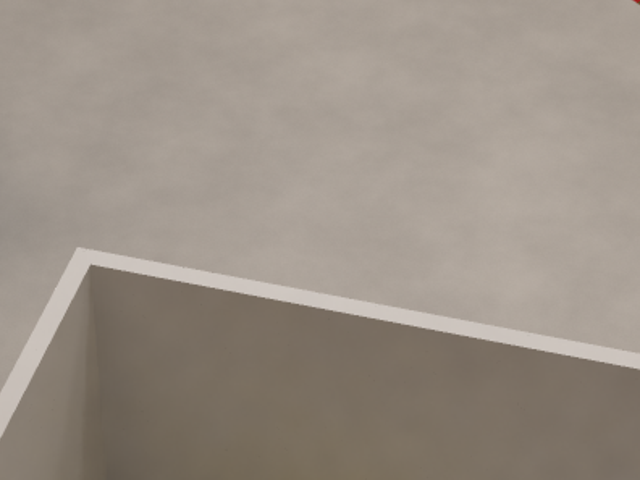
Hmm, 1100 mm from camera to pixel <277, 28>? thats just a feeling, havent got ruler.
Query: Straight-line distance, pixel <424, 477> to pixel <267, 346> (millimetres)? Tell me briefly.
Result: Around 83 mm.
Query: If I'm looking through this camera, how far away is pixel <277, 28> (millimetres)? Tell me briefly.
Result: Estimated at 1218 mm.
